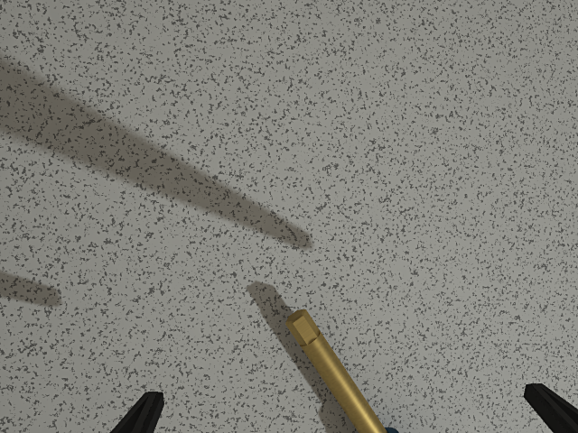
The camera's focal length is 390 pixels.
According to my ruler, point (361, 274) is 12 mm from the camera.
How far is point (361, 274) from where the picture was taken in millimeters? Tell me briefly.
It looks closer to 154 mm, so I'd double-check that 12 mm.

